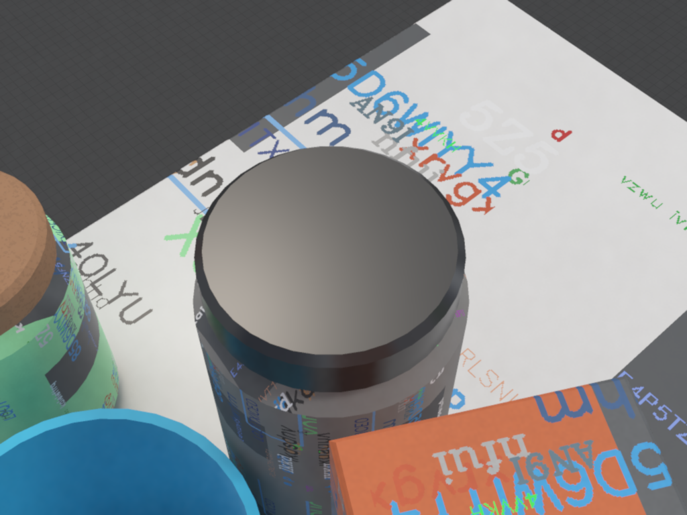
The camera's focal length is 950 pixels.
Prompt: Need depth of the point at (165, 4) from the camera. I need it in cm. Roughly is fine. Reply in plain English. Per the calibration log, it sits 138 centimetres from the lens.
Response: The point at (165, 4) sits 138 centimetres from the camera.

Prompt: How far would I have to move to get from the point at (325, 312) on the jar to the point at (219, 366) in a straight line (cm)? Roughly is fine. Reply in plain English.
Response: The 3D distance between the point at (325, 312) on the jar and the point at (219, 366) comes to 3 centimetres.

